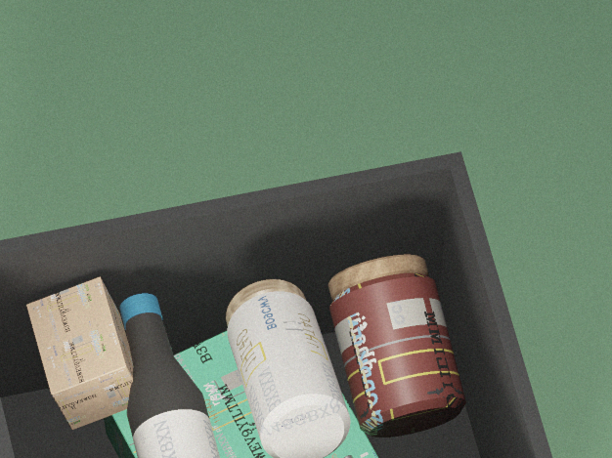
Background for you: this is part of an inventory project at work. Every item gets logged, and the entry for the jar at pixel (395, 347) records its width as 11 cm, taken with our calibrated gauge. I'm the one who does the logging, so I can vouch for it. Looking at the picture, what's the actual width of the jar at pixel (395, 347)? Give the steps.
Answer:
Real size = 11.0 cm, as given
So the width is 11.0 cm.
